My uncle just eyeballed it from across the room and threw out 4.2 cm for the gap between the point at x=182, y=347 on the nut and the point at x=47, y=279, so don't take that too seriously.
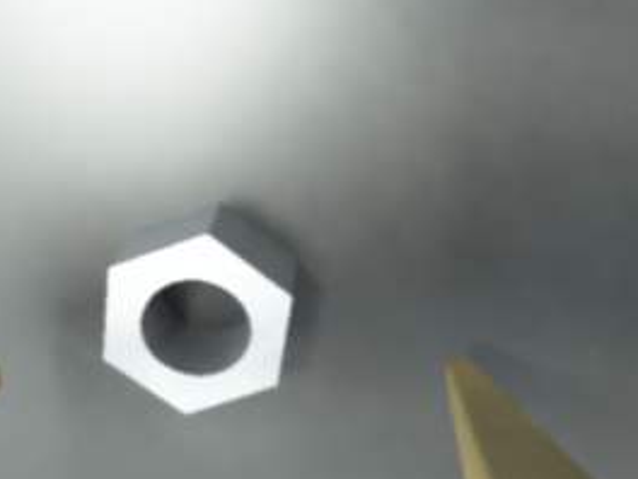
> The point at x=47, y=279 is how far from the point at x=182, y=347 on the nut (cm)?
3.1
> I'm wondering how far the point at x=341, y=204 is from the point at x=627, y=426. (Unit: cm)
8
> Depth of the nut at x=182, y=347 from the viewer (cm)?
15.5
